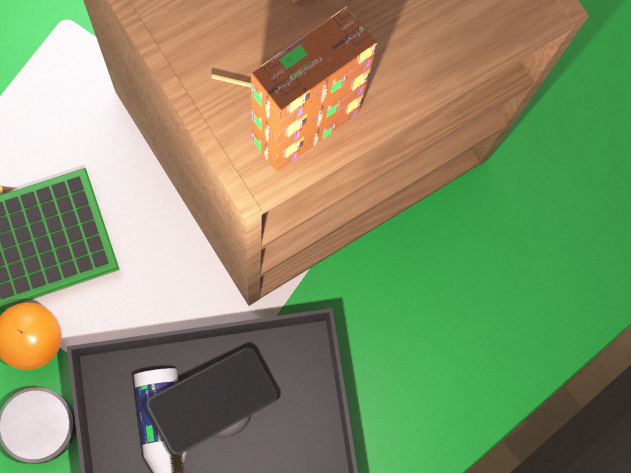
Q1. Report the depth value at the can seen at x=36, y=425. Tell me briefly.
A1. The can seen at x=36, y=425 sits about 144 cm away.

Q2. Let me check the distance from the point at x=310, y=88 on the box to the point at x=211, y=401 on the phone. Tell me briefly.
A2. About 60.4 cm.

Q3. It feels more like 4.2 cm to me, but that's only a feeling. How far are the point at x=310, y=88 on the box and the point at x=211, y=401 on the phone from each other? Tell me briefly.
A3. Around 60.4 cm, point to point.

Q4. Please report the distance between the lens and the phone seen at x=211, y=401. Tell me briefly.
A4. About 140.4 cm from the camera.

